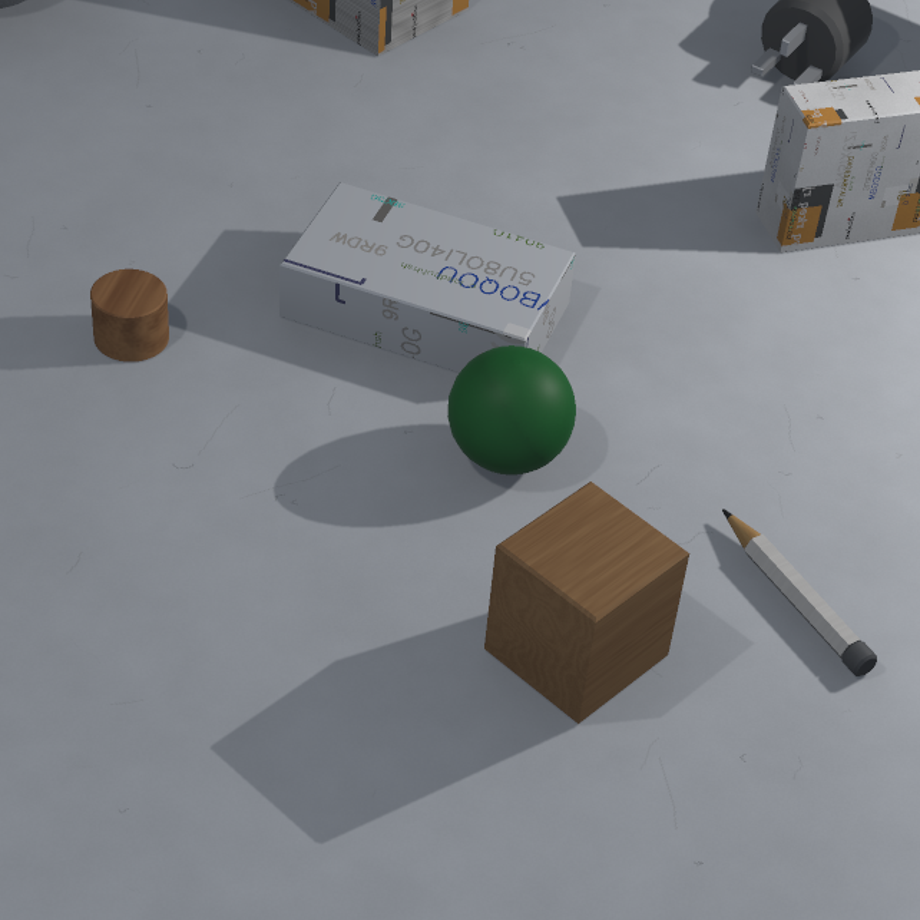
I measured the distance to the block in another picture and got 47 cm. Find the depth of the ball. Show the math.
Actual span: about 4.7 cm
Opposite edges: (454, 438), (568, 381)
Span in pixels = sqrt((568 - 454)^2 + (438 - 381)^2) = 127 px
Focal length: about 2140 px
Distance from the camera = focal length * actual span / span in pixels = 2140 * 4.7 / 127 = 79.2 cm
